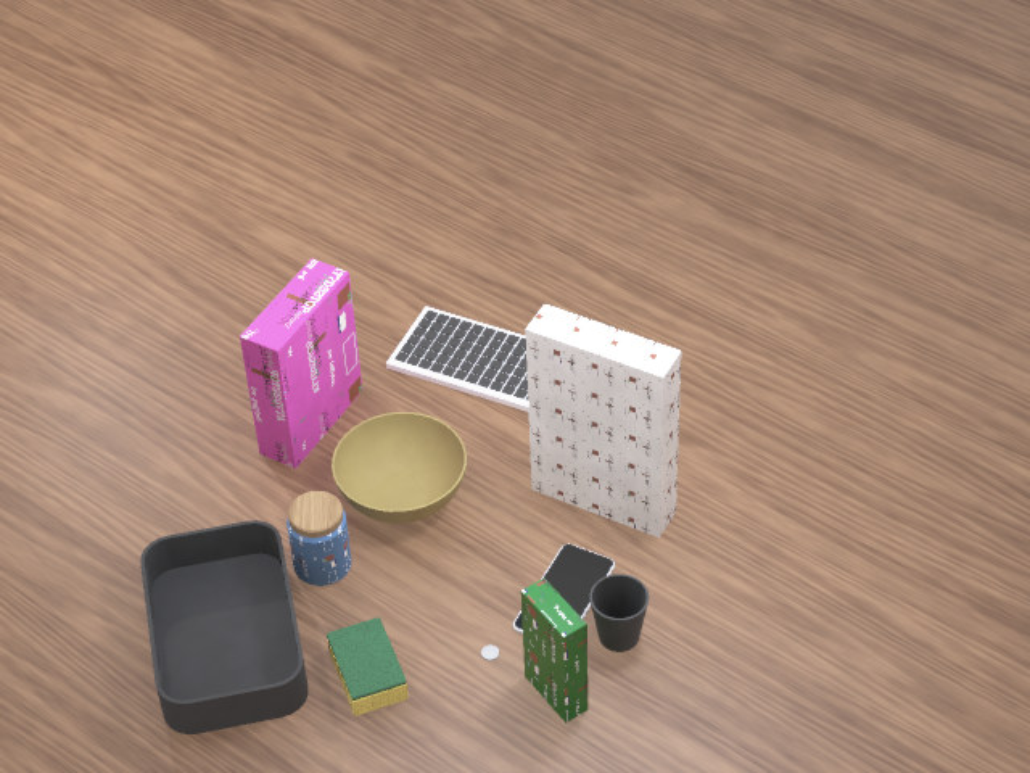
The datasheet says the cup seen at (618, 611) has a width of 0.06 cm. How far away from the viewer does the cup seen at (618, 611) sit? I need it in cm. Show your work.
0.06 cm can't be right, so I'll go by the picture.
Actual span: about 6.5 cm
Edges: (593, 612), (644, 612)
Span in the image = 644 - 593 = 51 px
Focal length: about 2170 px
Distance = focal length * actual span / span in the image = 2170 * 6.5 / 51 = 276.6 cm
